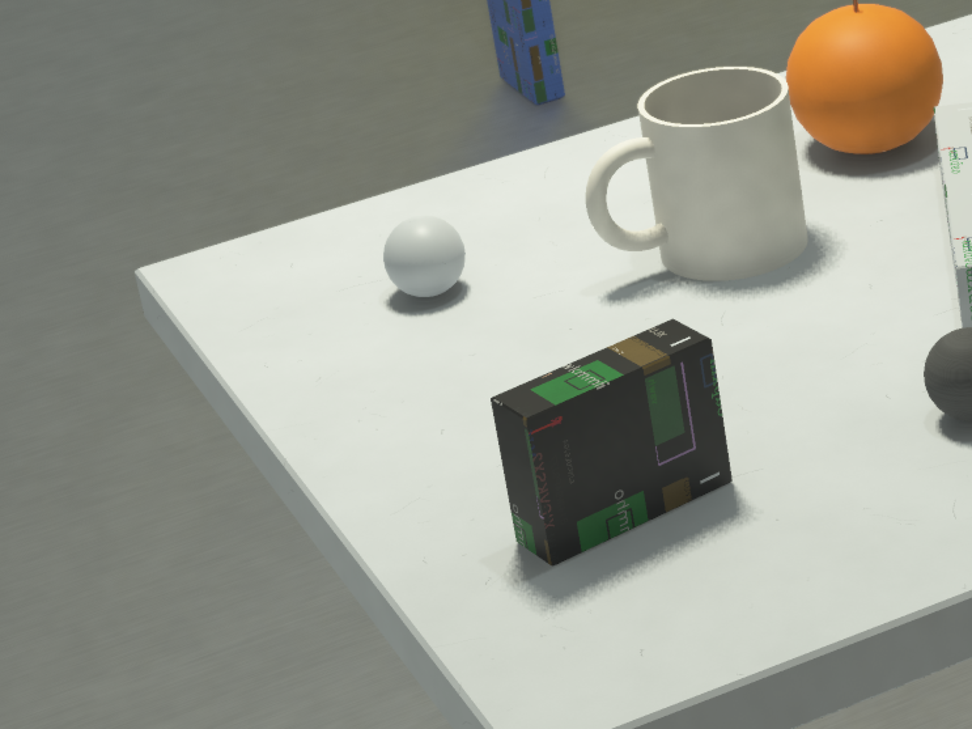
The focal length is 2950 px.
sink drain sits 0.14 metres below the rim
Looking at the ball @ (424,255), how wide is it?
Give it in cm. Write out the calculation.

Distance from the camera ≈ 142.4 cm
Endpoints: (383, 255), (465, 255)
Size in pixels = 465 − 383 = 82 px
Actual size = distance from the camera × size in pixels / focal length = 142.4 × 82 / 2950 = 4.0 cm
